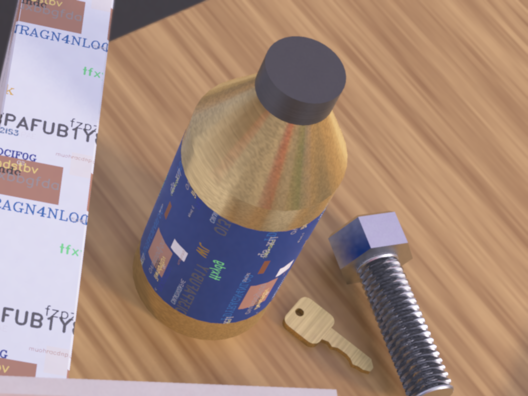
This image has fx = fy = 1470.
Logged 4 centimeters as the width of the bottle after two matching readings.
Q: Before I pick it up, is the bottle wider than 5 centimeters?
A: No.
